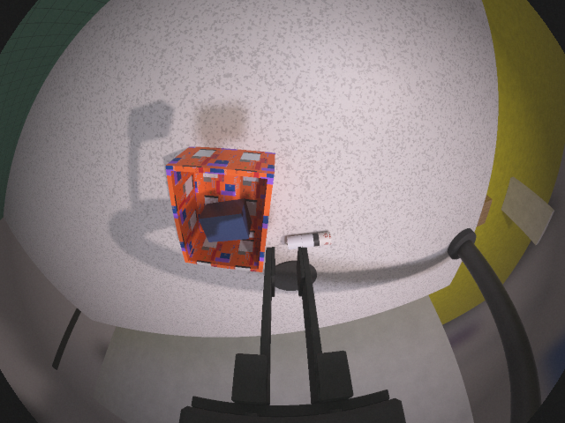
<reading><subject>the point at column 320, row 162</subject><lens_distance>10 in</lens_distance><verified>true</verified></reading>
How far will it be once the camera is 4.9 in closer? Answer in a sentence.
That would be 5.1 in.
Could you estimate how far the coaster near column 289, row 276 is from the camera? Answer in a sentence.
The depth is 14.9 in.
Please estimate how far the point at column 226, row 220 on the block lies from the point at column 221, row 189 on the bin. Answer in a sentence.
It comes to 1.9 in.
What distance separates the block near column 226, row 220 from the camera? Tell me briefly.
Depth: 10 in.
